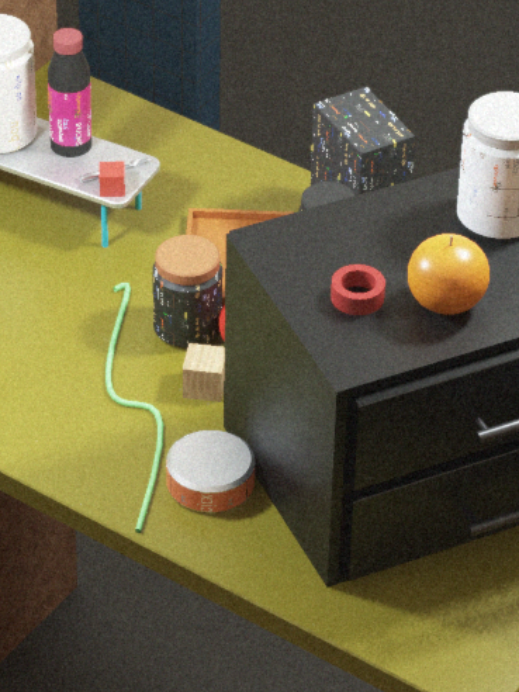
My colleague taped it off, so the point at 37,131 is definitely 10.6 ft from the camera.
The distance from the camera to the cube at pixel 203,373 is 9.8 ft.
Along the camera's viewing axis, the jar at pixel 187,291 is 9.9 ft out.
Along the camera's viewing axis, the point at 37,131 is 10.6 ft out.
